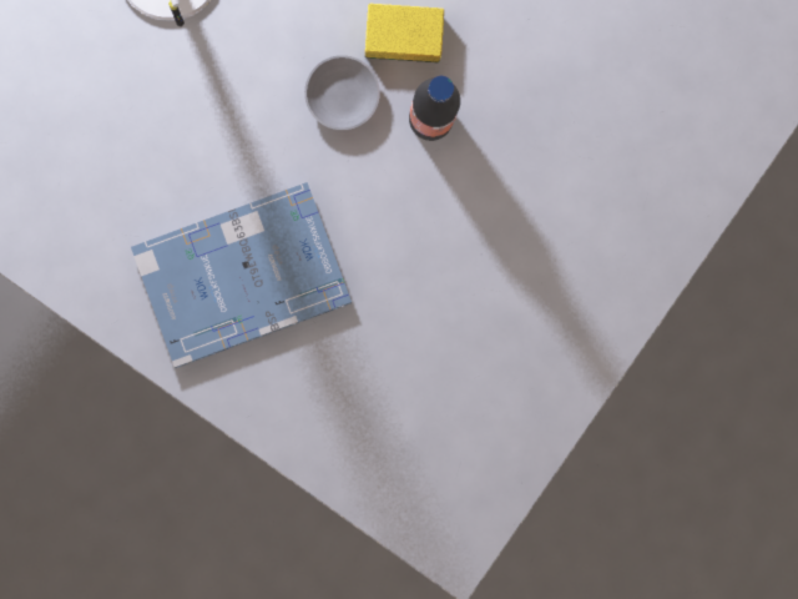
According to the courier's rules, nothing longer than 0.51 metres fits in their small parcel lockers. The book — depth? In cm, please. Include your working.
Physical span: about 24.9 cm
Opposite edges: (152, 307), (329, 242)
Span in pixels = sqrt((329 - 152)^2 + (307 - 242)^2) = 189 px
Focal length: about 1780 px
Depth = focal length * physical span / span in pixels = 1780 * 24.9 / 189 = 234.5 cm
